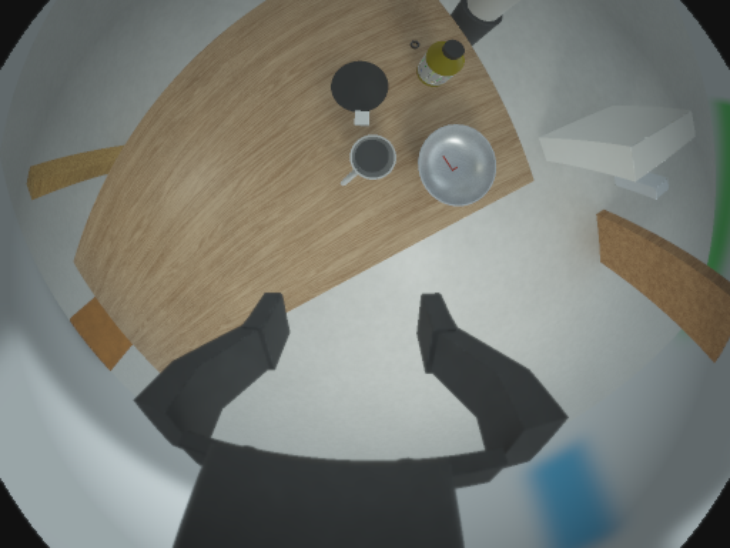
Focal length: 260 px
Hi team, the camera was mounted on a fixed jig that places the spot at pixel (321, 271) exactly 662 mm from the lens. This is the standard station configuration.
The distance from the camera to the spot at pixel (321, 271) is 662 mm.
